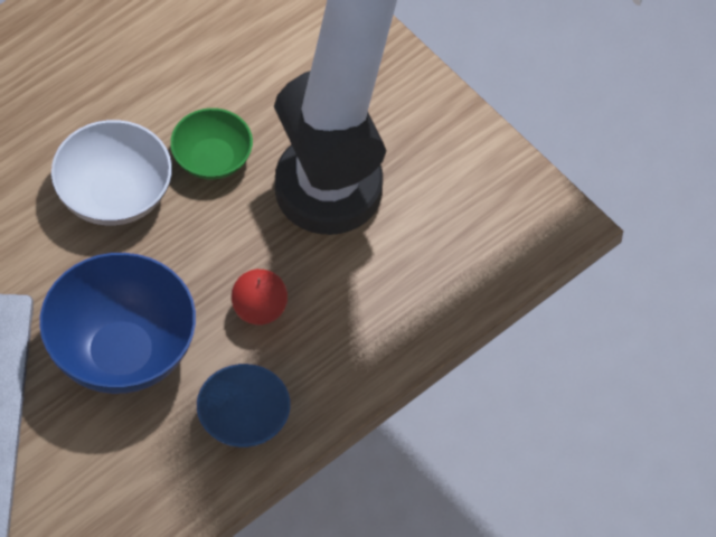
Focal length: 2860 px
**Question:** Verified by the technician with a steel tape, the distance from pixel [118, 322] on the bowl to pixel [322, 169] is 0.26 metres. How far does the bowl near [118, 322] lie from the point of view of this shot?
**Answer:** 2.88 metres.

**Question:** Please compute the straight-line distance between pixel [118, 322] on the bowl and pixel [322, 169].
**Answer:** 0.26 metres.

